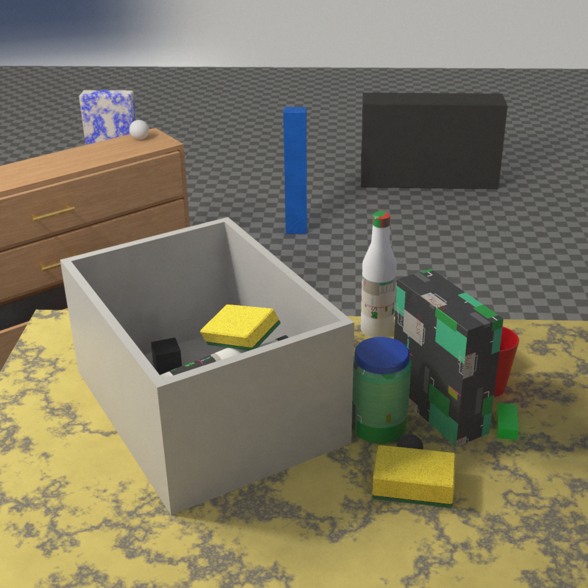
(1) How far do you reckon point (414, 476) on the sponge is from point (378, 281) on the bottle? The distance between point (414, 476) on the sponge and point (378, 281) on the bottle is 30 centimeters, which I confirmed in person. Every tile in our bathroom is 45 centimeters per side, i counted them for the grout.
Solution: I get 30 centimeters.
